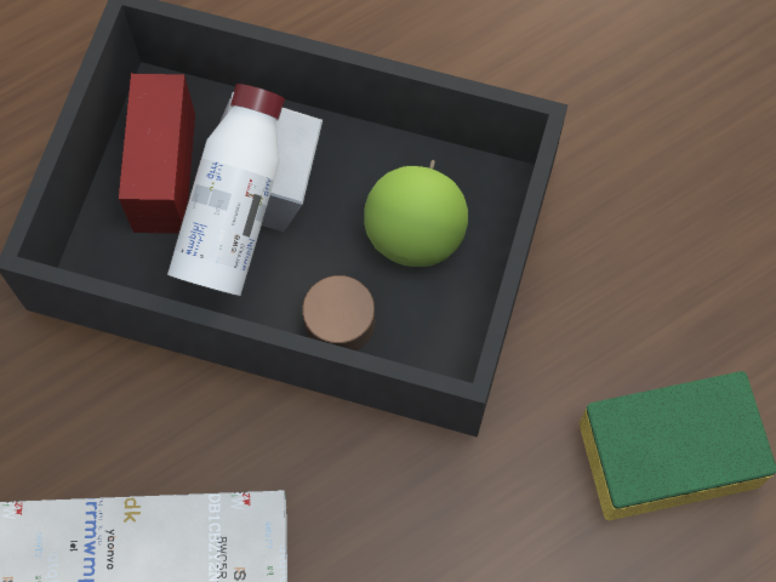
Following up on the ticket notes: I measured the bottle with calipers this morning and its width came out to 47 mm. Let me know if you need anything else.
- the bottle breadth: 47 mm
